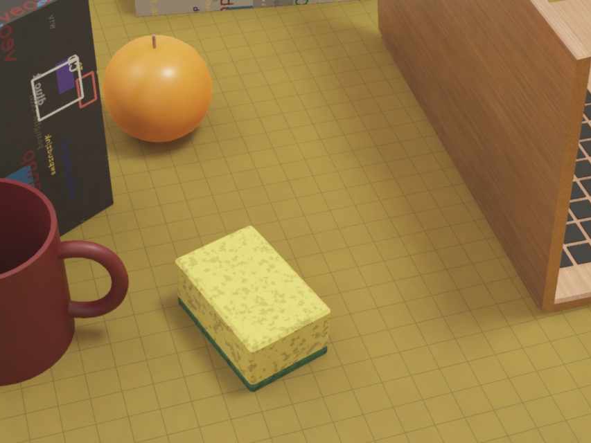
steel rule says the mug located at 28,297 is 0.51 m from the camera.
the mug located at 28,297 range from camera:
0.51 m.
